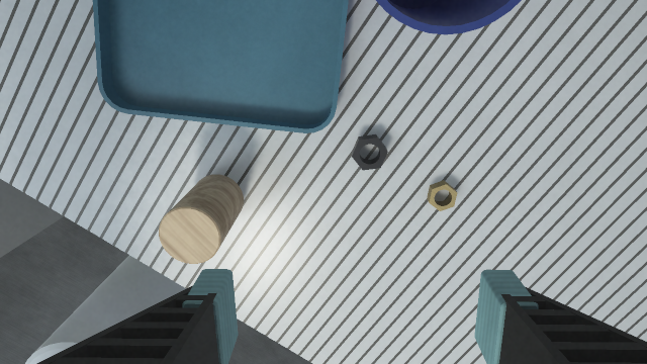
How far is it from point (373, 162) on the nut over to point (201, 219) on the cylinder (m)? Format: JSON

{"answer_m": 0.108}

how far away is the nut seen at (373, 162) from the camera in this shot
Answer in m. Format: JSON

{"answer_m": 0.274}

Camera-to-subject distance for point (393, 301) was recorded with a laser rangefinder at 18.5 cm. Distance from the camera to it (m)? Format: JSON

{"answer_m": 0.185}

